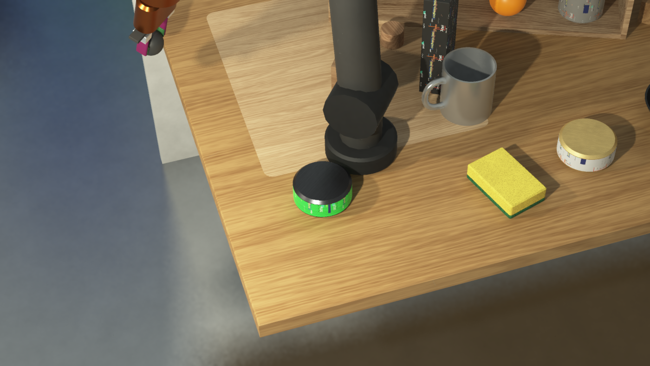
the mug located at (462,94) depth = 1.72 meters
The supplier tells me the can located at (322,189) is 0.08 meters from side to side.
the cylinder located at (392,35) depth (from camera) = 1.8 meters
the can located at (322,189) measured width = 0.08 meters
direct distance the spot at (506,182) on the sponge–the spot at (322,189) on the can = 0.25 meters
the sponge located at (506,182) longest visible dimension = 0.1 meters
